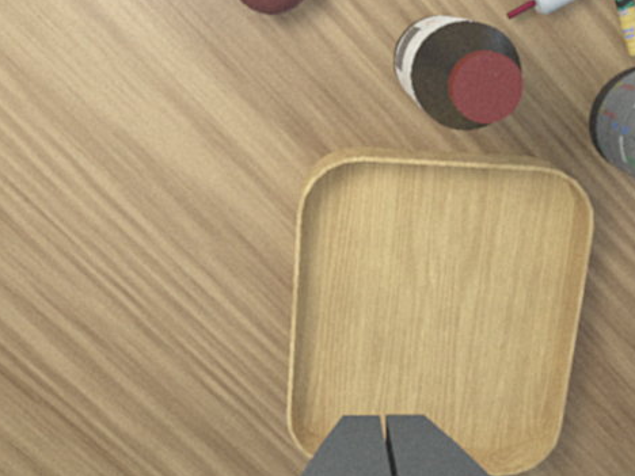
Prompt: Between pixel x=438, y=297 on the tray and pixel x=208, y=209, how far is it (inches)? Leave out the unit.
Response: 6.4

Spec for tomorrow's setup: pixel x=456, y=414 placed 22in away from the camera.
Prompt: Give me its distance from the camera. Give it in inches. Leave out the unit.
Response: 22.4

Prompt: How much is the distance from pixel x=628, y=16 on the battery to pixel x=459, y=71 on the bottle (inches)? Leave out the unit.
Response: 7.7

